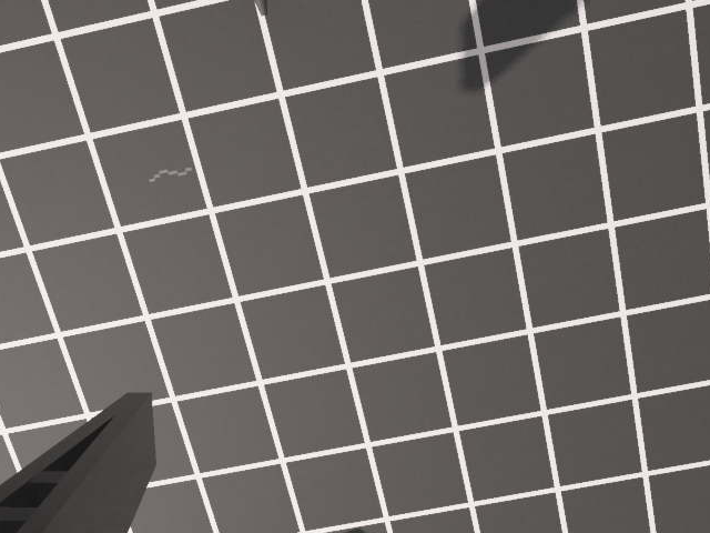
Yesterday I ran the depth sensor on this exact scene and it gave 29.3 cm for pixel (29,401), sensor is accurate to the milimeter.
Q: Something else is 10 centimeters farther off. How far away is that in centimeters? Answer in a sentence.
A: It works out to 39.3 centimeters.
